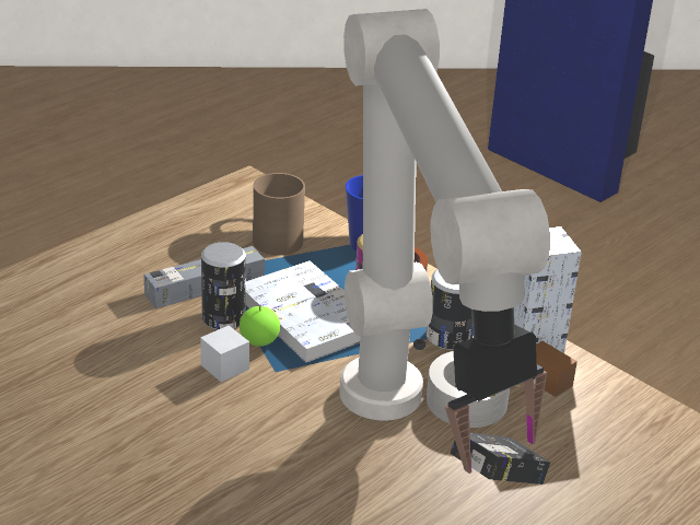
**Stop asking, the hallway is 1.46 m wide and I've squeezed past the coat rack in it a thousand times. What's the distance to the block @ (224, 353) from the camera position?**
roughly 1.89 m

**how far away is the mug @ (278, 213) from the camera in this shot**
roughly 2.16 m

